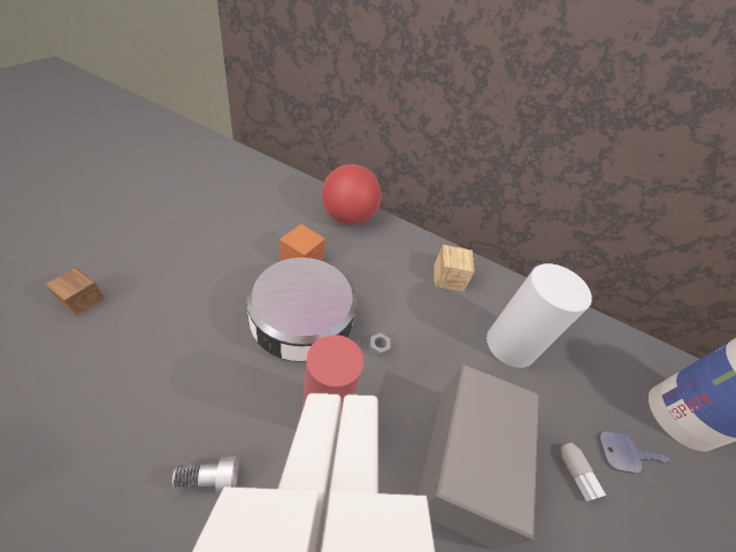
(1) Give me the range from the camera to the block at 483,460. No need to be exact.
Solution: Approximately 0.21 m.
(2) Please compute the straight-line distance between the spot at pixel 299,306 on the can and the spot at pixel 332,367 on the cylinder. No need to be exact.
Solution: approx 0.09 m
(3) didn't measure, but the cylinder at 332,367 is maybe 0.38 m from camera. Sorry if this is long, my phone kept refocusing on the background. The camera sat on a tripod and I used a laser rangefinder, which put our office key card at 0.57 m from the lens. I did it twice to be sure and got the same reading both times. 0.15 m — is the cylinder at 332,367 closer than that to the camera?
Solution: nope
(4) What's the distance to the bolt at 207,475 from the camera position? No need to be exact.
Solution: Roughly 0.22 m from the viewpoint.
